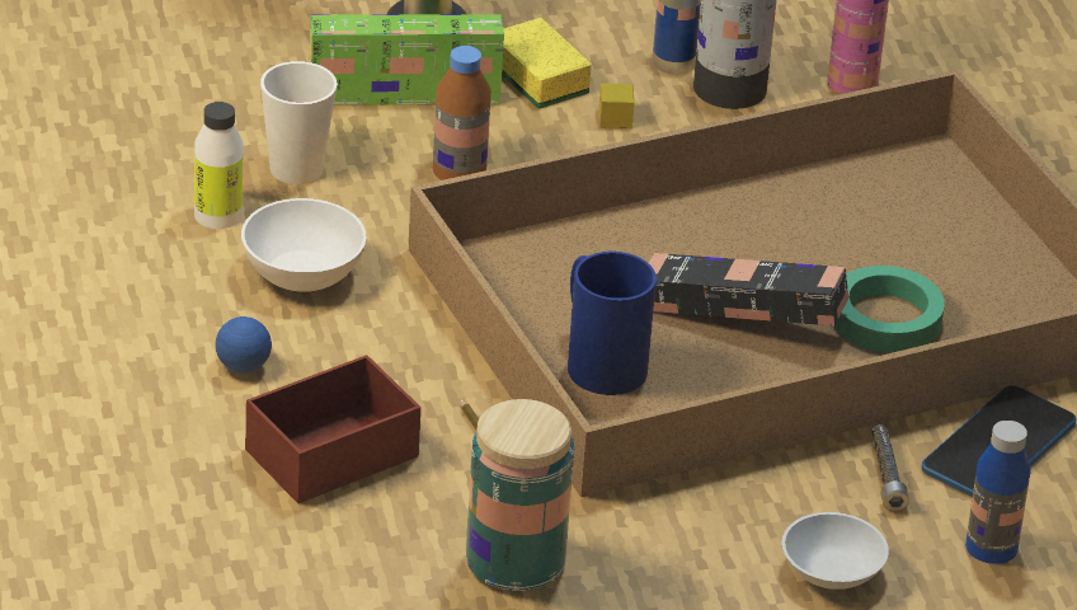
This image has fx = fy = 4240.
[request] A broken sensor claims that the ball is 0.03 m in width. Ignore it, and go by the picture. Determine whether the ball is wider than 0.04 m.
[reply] Yes
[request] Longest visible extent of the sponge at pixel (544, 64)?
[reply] 0.1 m
